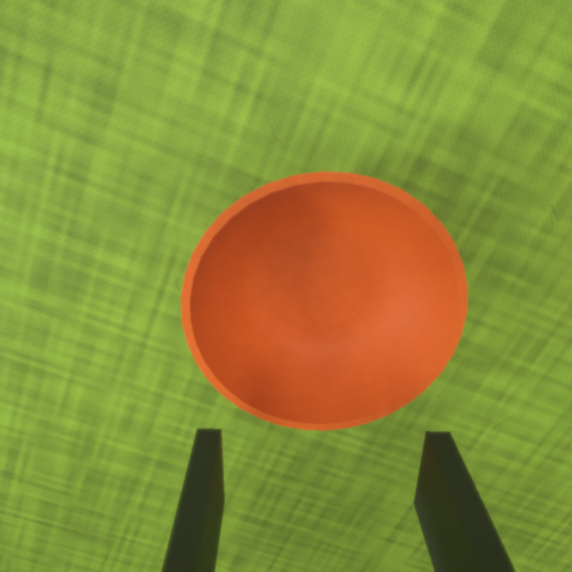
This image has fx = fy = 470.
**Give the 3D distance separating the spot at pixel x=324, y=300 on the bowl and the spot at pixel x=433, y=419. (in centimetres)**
About 7.9 cm.

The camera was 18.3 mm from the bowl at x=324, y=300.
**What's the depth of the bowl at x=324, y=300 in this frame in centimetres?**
I think there's been a mix-up: it looks like 18.3 cm, not 18.3 mm.

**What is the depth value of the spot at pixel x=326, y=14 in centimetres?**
About 14.9 cm.

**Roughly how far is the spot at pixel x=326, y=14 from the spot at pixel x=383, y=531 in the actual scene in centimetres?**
About 23 cm.

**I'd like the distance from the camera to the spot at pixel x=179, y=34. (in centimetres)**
About 15.1 cm.

